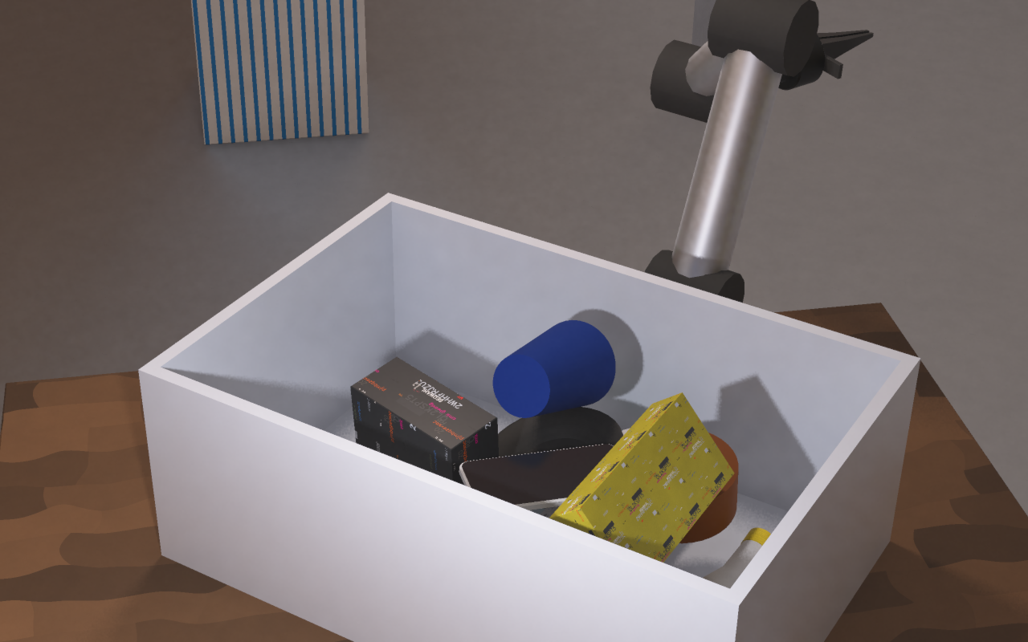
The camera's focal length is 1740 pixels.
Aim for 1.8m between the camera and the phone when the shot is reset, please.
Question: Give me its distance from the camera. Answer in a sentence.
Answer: That's 1.55m.

